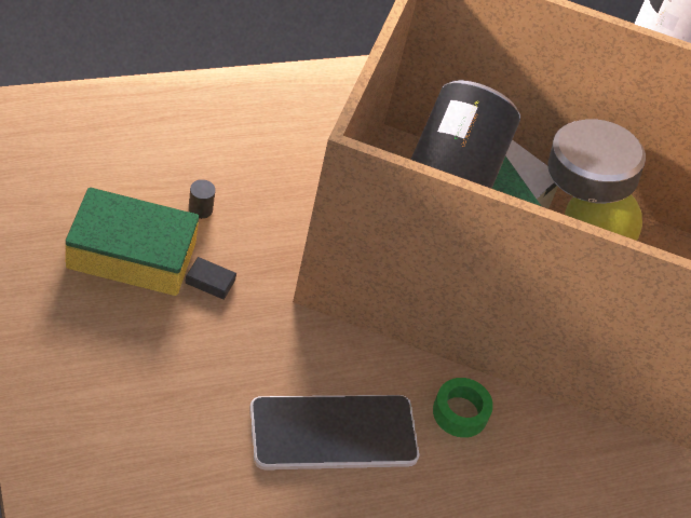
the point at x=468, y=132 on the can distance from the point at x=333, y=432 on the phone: 278 millimeters
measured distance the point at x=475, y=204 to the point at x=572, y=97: 270 millimeters
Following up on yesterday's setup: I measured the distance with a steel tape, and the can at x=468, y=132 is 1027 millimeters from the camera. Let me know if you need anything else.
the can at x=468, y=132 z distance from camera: 1027 millimeters
